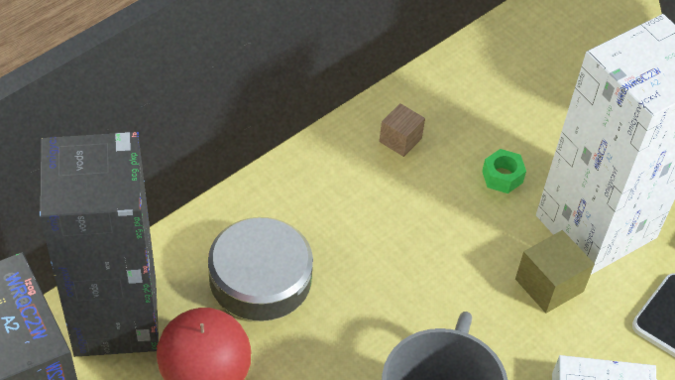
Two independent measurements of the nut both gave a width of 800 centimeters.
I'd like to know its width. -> 800 centimeters can't be right. It looks like about 3.6 centimeters.
